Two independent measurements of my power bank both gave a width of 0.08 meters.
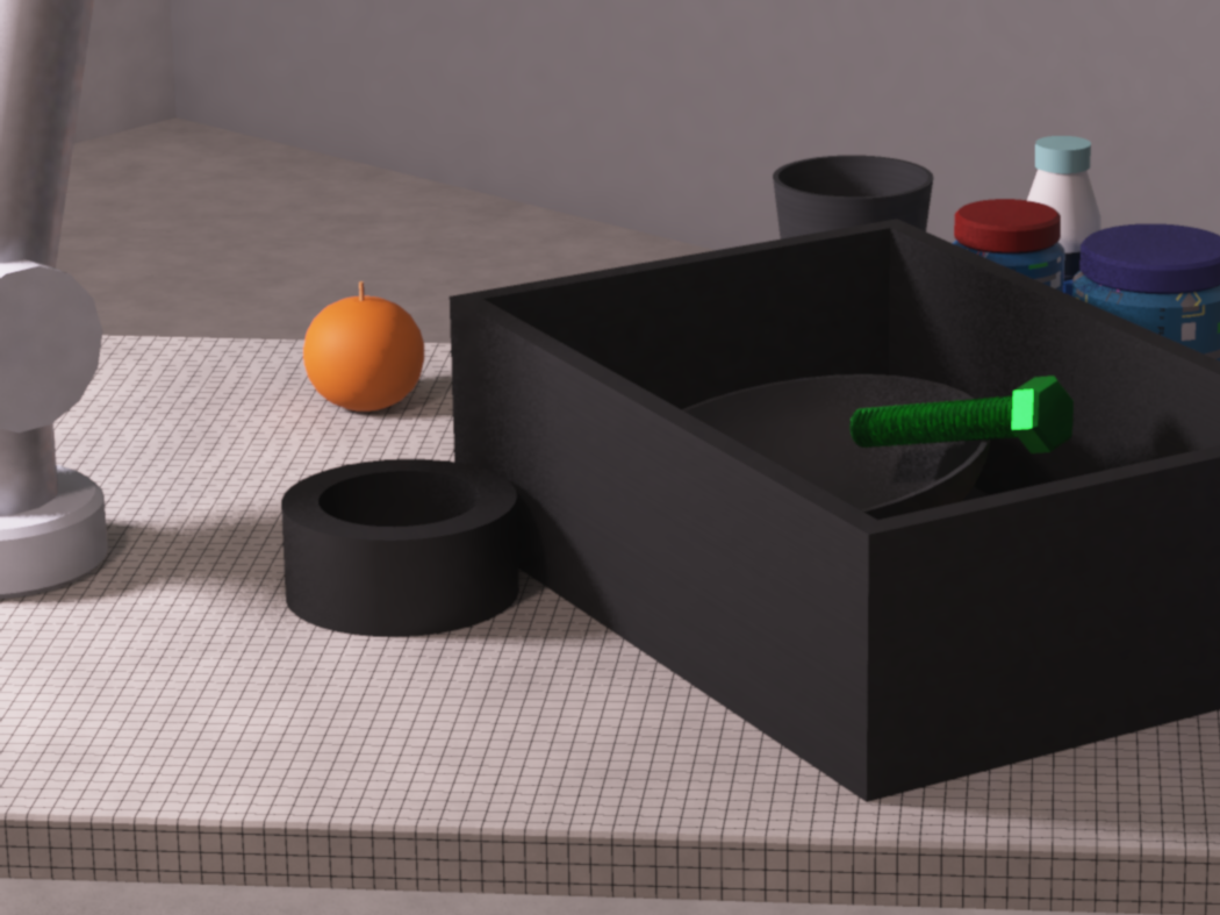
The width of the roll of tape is 0.11 meters.
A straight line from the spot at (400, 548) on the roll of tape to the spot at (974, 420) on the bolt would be 0.28 meters long.
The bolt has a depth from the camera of 1.81 meters.
